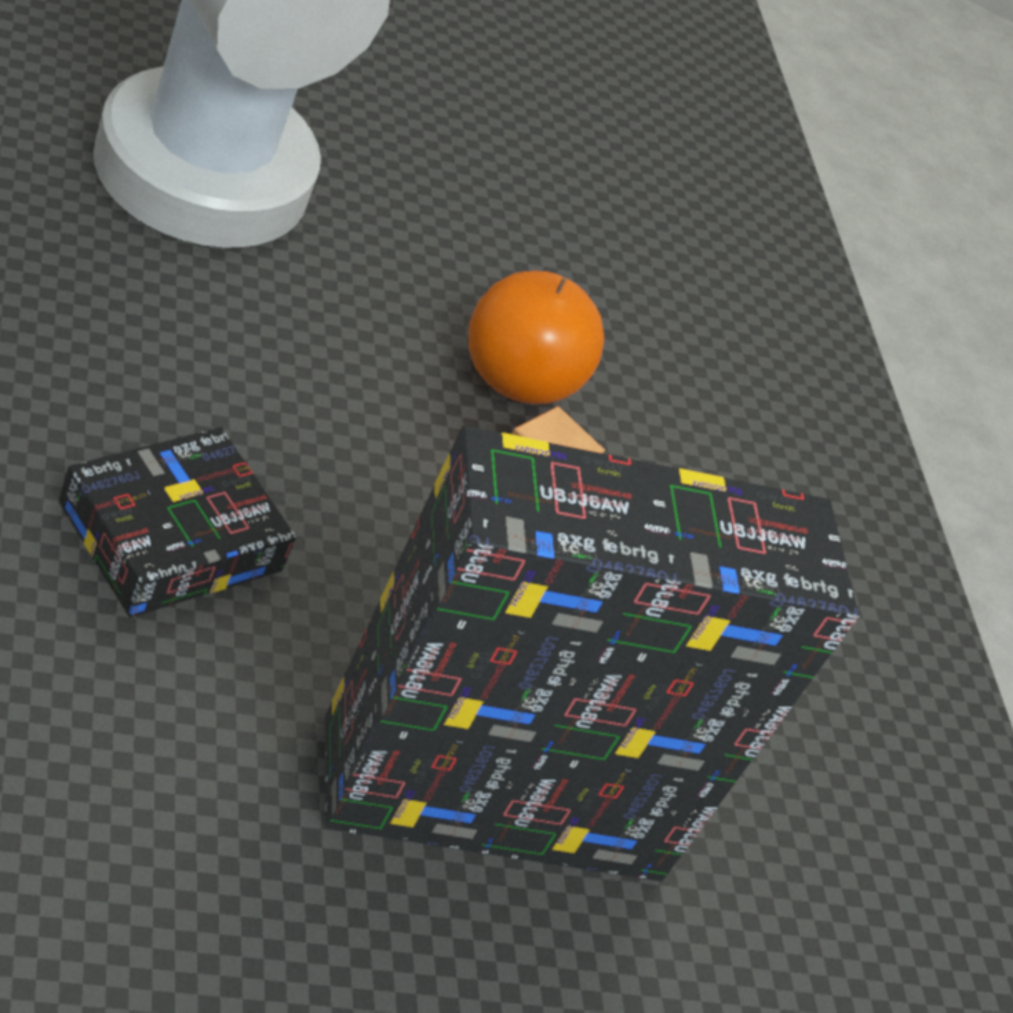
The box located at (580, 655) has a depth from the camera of 785 mm.
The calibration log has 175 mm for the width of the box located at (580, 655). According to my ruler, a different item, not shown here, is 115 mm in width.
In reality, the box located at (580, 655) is 175 mm wide.
